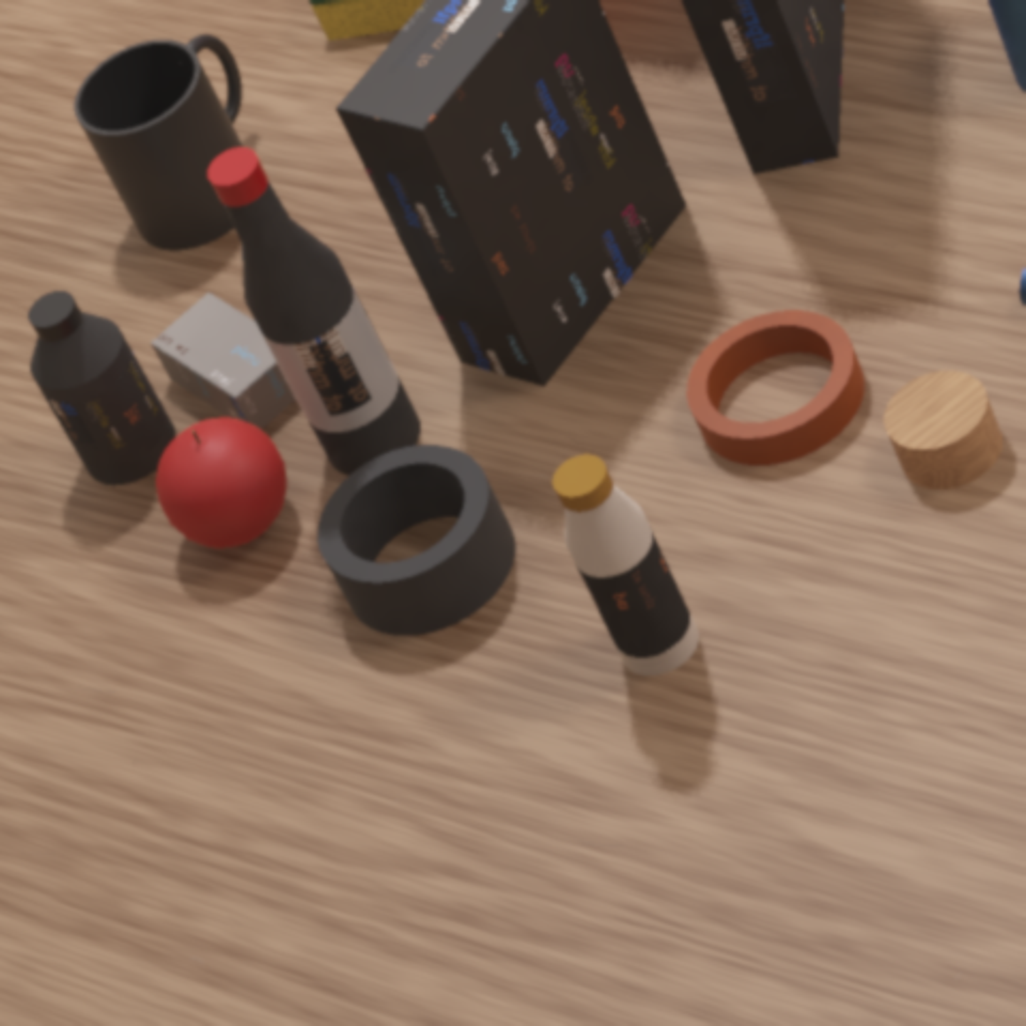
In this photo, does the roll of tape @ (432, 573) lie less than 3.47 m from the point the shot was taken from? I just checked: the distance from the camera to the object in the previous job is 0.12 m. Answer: yes
